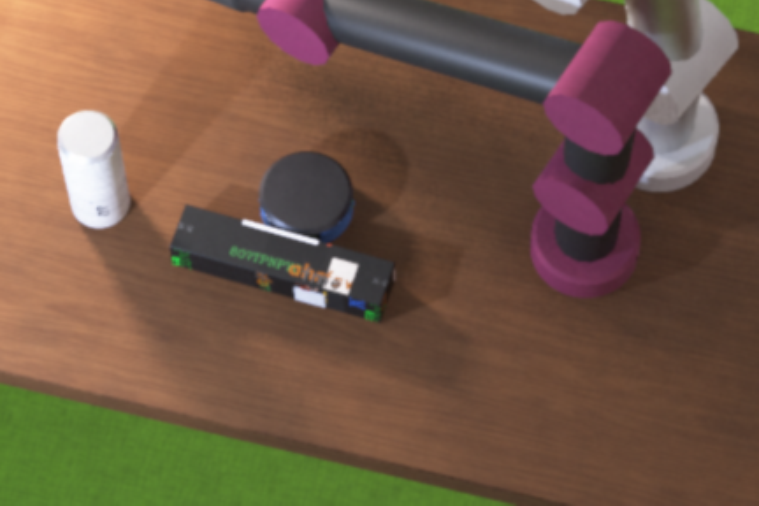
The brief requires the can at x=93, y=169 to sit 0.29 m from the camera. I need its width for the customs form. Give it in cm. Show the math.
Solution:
Depth ≈ 260.7 cm
Endpoints: (66, 174), (121, 163)
Span in pixels = √((121 - 66)² + (174 - 163)²) = 56 px
Focal length ≈ 2970 px
Actual span = depth · span in pixels / focal length = 260.7 · 56 / 2970 = 4.9 cm
